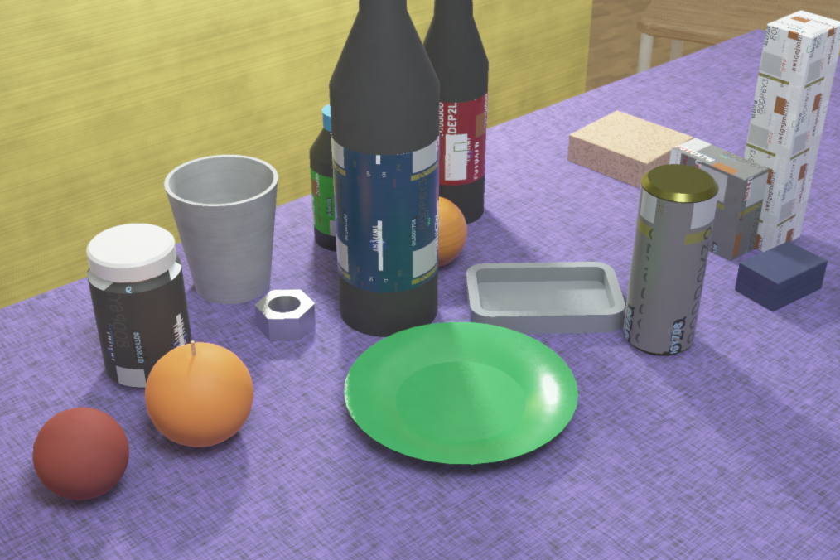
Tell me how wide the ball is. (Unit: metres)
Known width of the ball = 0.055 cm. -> About 0.055 meters, going by the photo. Is 0.055 cm a typo?
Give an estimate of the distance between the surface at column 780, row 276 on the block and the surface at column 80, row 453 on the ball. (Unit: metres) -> 0.532 meters
